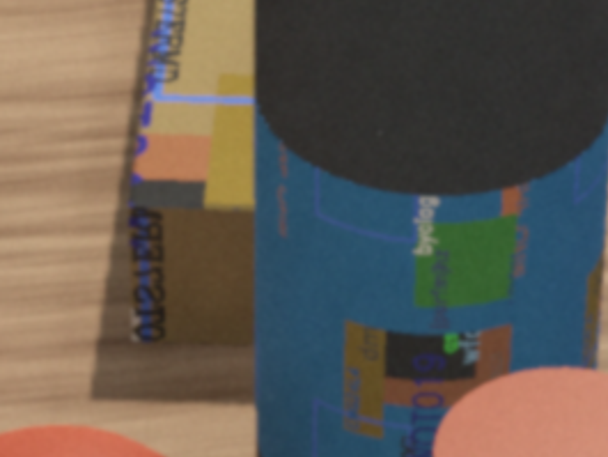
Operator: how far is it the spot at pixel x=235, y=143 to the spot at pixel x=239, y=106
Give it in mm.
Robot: 12 millimeters
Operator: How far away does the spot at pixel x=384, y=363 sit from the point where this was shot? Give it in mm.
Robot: 617 millimeters
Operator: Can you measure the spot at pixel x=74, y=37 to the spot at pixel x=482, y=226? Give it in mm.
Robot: 244 millimeters
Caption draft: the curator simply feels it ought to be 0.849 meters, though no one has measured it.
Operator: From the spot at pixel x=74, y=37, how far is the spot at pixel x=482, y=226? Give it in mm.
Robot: 244 millimeters
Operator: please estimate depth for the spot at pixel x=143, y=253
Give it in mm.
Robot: 728 millimeters
